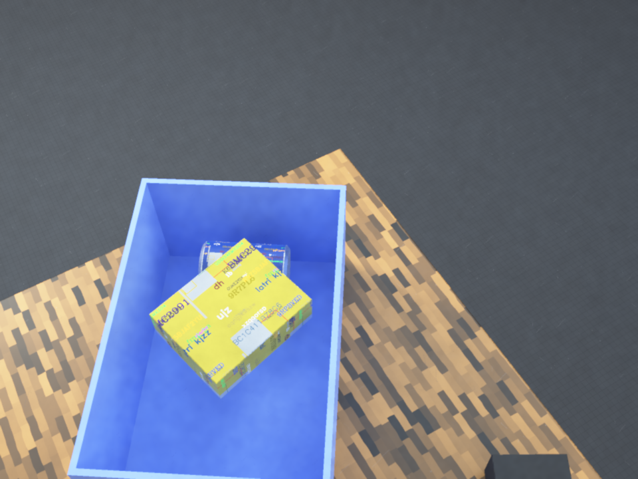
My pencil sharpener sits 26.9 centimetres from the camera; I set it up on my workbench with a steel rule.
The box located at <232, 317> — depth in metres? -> 0.854 m.
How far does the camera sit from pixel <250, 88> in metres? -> 2.451 m.
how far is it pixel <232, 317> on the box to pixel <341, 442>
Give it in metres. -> 0.225 m.
